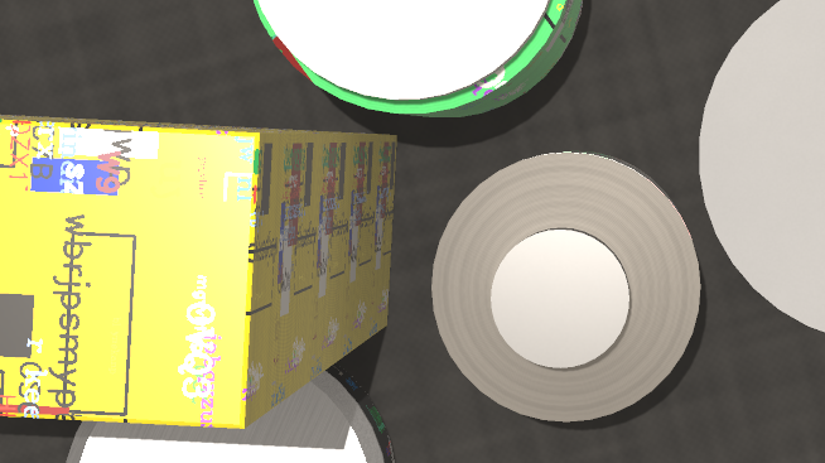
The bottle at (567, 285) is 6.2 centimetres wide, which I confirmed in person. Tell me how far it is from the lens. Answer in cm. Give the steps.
Real size: about 6.2 cm (given)
Edges: (436, 322), (694, 252)
Apparent size = sqrt((694 - 436)^2 + (322 - 252)^2) = 267 px
Focal length: about 2890 px
Distance = focal length * real size / apparent size = 2890 * 6.2 / 267 = 67.1 cm
